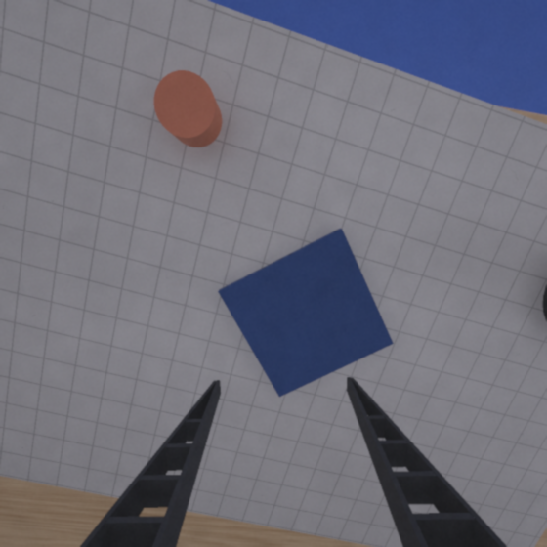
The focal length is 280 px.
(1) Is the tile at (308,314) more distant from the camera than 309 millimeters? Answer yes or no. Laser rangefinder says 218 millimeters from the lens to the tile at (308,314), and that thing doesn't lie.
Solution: No
